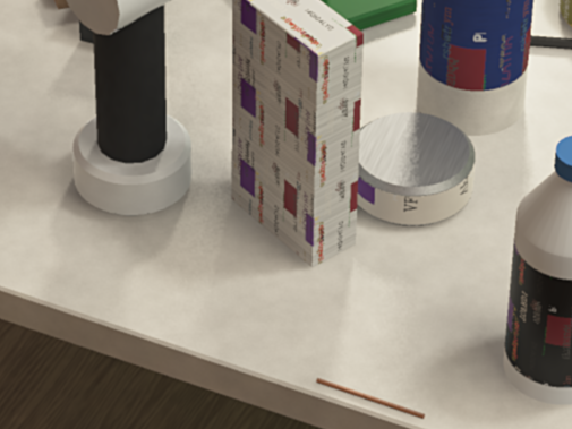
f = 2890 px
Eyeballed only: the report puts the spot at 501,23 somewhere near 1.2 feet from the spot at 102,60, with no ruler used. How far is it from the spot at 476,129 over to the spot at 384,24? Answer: About 0.5 feet.
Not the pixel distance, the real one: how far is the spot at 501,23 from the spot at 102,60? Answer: About 0.9 feet.
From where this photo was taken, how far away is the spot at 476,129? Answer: About 6.5 feet.
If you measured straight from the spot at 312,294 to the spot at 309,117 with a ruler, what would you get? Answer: About 0.4 feet.
